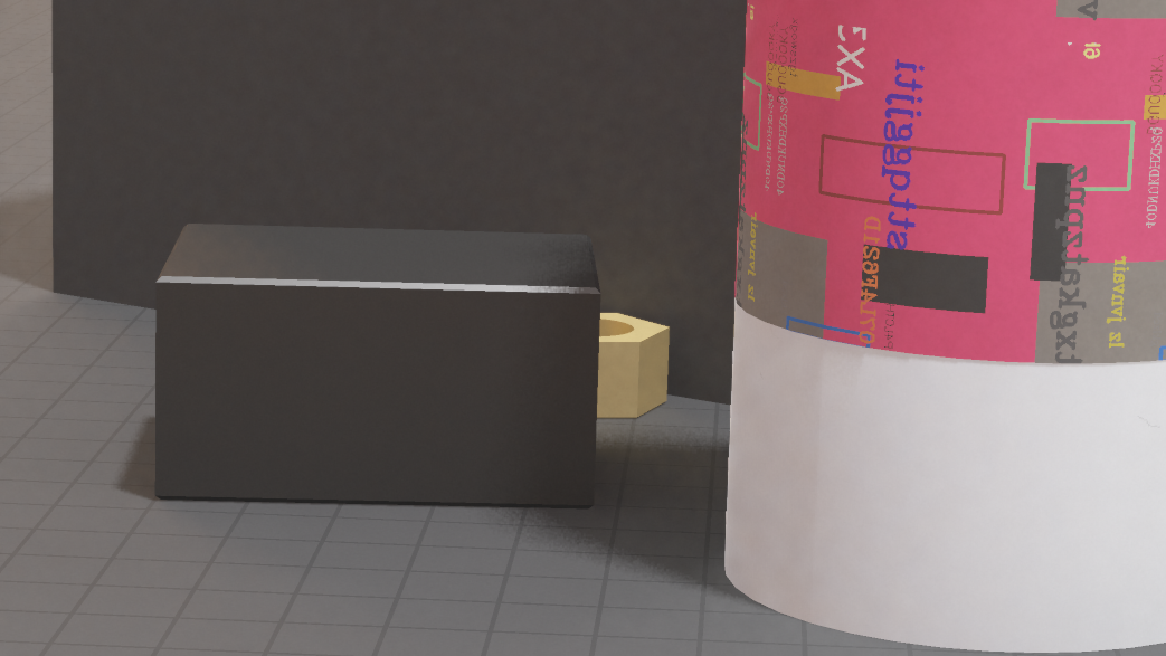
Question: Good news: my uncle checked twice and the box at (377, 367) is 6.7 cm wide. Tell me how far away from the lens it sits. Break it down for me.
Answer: True size ≈ 6.7 cm (given)
Edge pixels: (156, 361), (597, 370)
Size in the image = sqrt((597 - 156)^2 + (370 - 361)^2) = 441 px
Focal length ≈ 3370 px
Distance from the camera = focal length * true size / size in the image = 3370 * 6.7 / 441 = 51.2 cm
